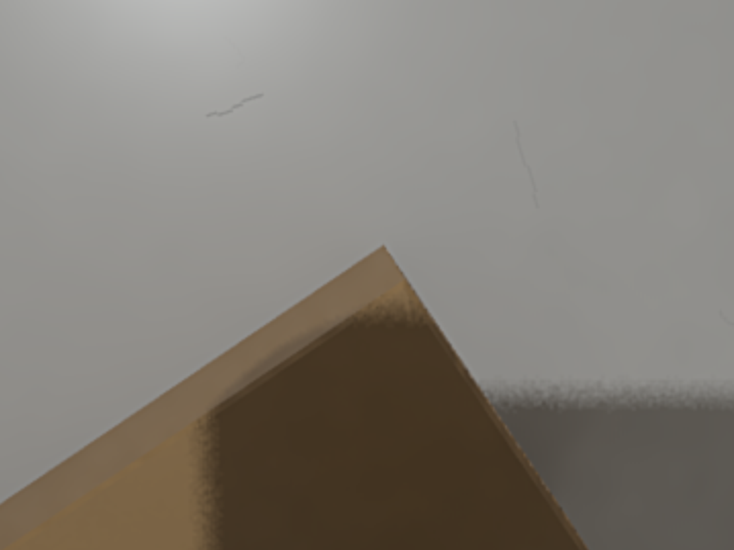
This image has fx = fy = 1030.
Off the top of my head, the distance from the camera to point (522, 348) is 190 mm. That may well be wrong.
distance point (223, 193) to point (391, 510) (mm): 63
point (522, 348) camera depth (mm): 141
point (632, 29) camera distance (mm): 138
